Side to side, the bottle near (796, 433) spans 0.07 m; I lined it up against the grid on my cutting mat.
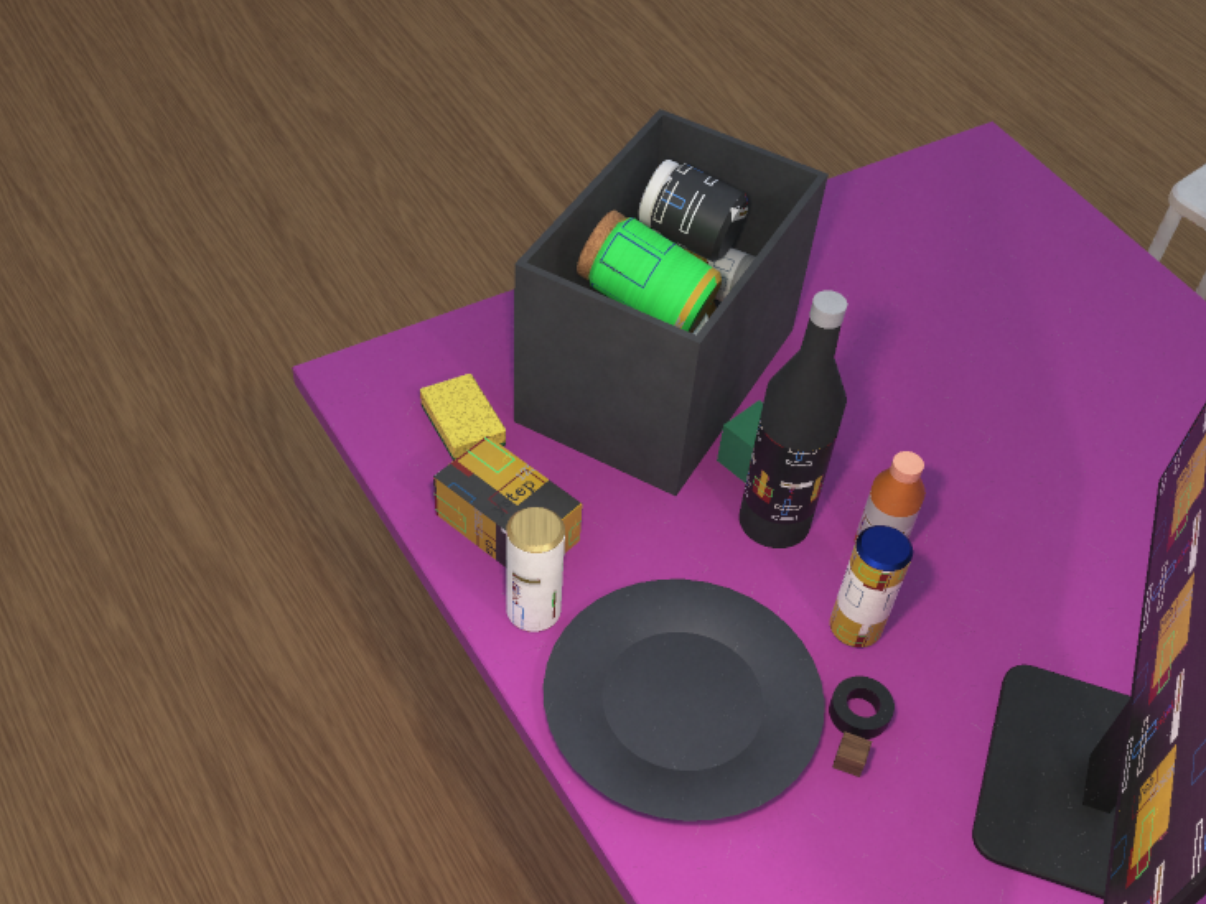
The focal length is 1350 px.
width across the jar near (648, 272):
0.07 m
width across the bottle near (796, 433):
0.07 m
